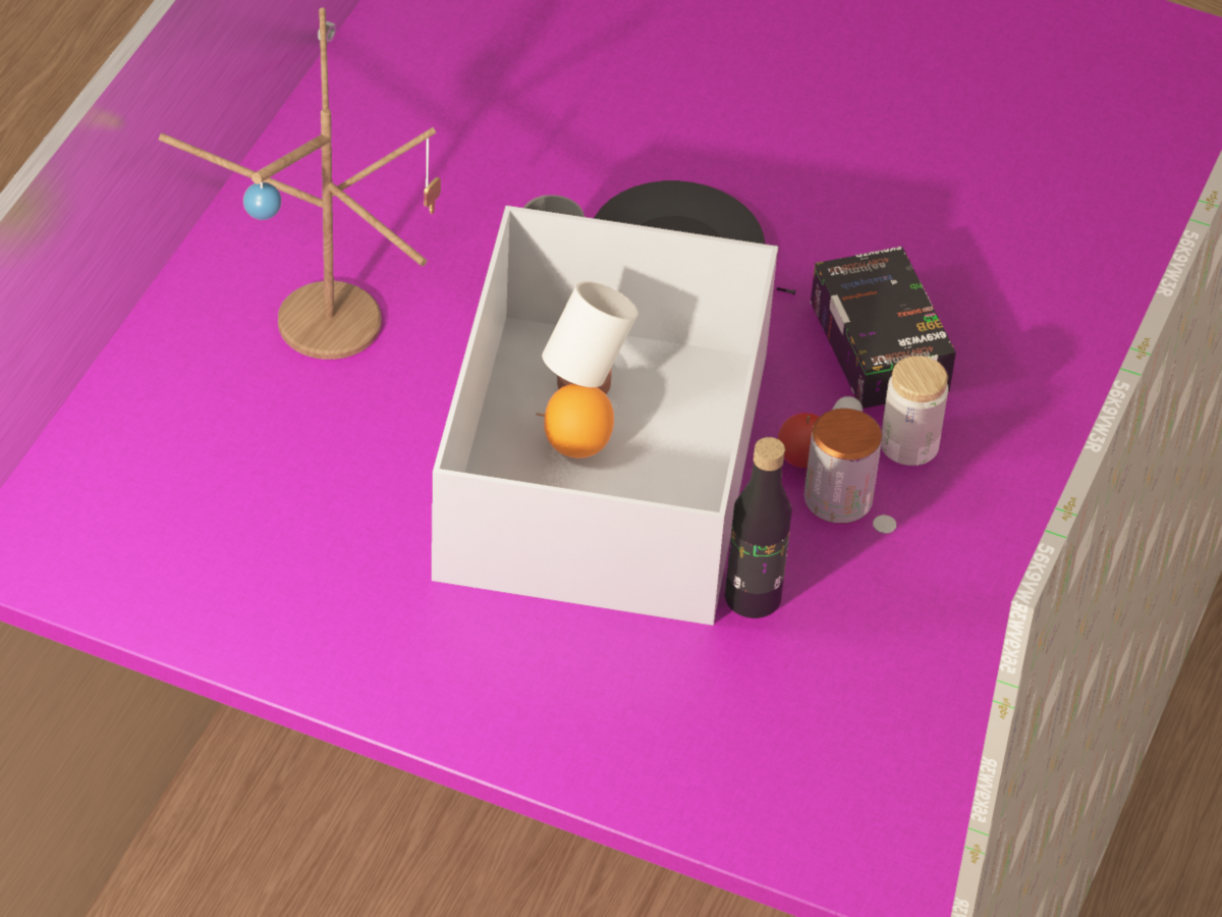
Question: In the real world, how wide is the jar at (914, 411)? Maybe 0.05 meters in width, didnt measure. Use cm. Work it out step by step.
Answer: Depth ≈ 395.3 cm
Opposite edges: (886, 406), (943, 415)
Size in the image = sqrt((943 - 886)^2 + (415 - 406)^2) = 58 px
Focal length ≈ 3680 px
Actual size = depth * size in the image / focal length = 395.3 * 58 / 3680 = 6.2 cm
